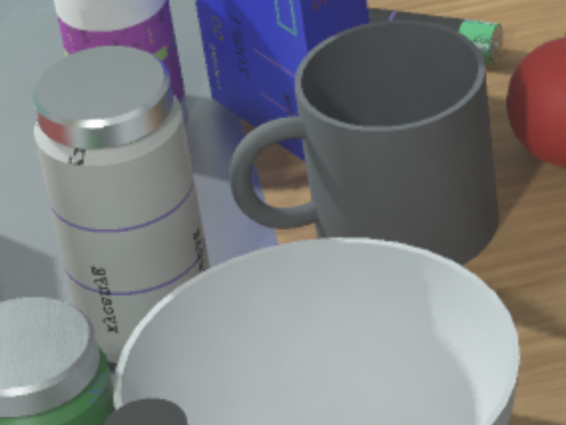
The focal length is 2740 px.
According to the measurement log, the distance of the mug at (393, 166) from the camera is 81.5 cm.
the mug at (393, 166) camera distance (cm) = 81.5
